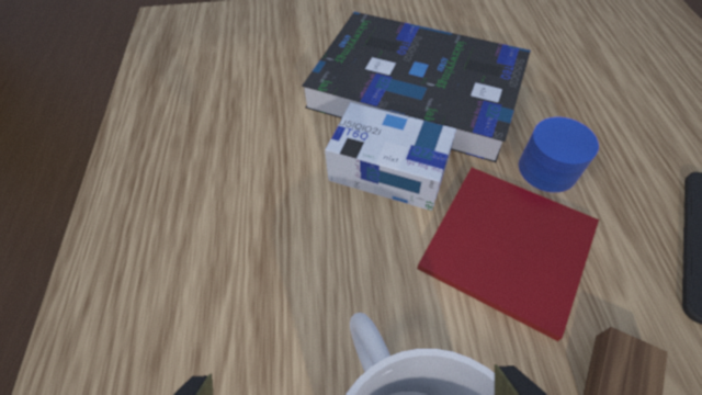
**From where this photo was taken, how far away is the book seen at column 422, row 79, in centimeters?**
40.3

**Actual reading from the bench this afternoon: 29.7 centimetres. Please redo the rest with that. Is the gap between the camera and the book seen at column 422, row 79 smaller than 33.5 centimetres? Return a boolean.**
True

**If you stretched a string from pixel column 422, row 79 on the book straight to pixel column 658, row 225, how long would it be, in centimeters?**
17.5

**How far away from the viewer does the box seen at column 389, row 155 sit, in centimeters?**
24.5

